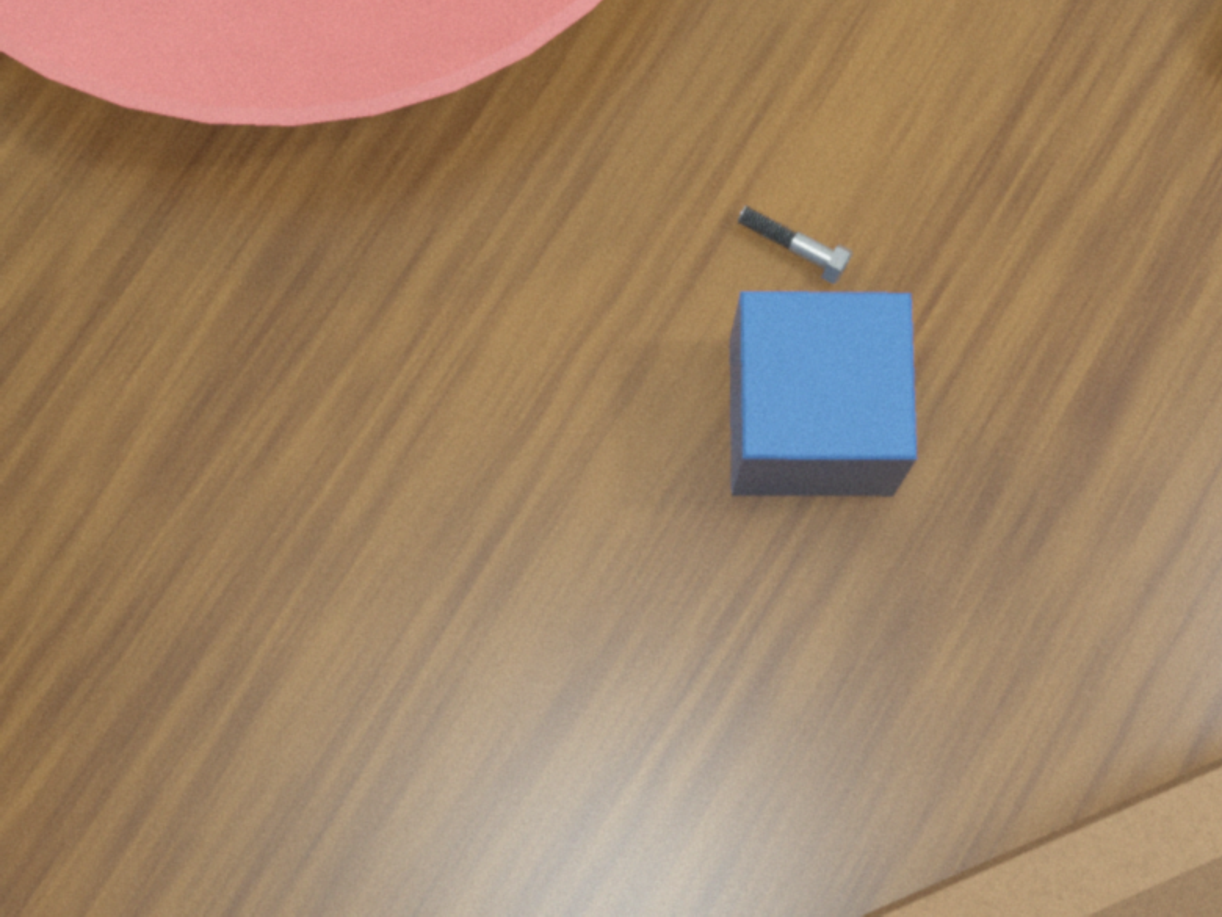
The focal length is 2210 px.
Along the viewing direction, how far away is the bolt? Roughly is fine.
roughly 0.39 m
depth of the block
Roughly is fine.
roughly 0.36 m
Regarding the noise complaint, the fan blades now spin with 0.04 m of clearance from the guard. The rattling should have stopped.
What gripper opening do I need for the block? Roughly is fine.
roughly 0.03 m
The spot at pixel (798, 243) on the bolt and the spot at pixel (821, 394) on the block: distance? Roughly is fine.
roughly 0.04 m
